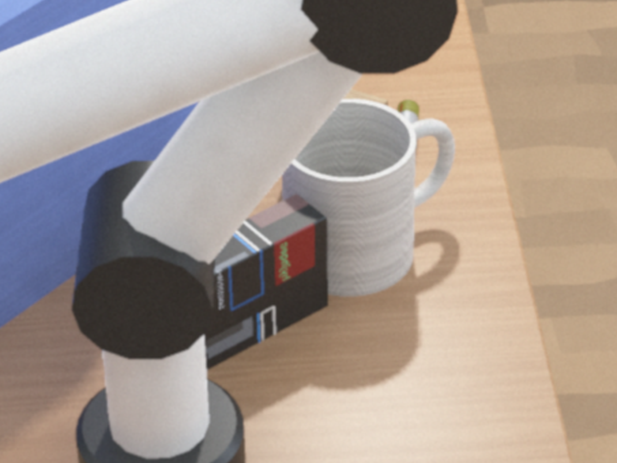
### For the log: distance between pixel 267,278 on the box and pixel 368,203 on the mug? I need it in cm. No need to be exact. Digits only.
7

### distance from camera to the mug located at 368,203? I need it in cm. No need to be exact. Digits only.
126

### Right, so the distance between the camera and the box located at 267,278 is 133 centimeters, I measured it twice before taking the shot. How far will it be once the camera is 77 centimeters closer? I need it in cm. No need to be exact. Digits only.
56

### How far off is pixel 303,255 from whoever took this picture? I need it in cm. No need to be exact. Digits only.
134

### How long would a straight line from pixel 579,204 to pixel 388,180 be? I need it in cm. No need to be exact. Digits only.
127

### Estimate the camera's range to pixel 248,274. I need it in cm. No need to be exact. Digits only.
132

